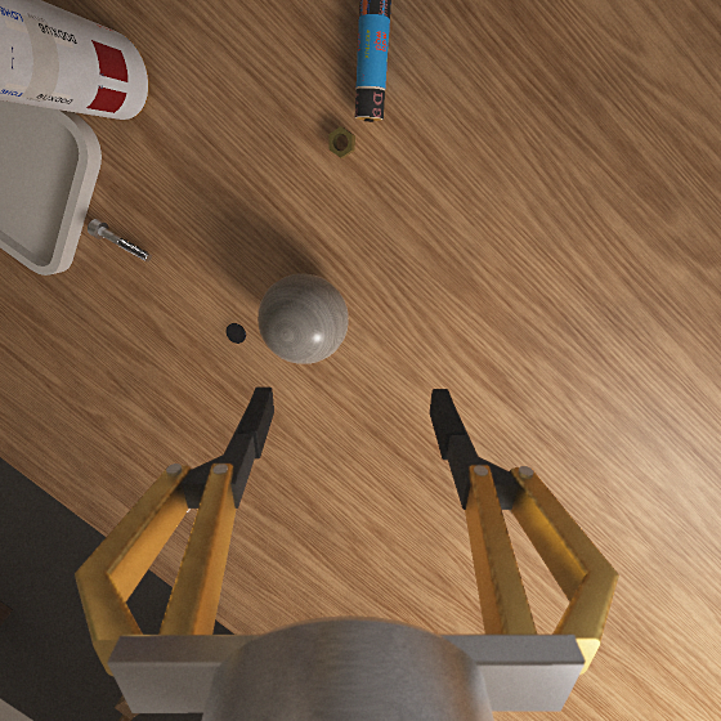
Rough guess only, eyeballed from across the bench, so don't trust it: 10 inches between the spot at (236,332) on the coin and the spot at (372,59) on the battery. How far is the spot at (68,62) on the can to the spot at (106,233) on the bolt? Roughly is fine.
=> 5 inches.
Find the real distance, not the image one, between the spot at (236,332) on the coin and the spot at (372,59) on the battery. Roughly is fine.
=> 9 inches.
